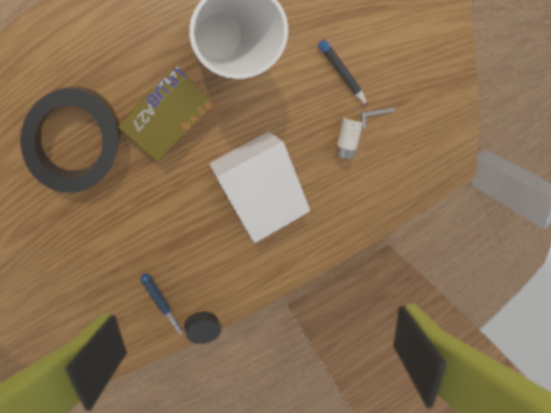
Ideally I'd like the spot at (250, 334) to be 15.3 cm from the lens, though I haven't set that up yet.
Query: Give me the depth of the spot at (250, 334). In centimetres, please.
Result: 173 cm or so.
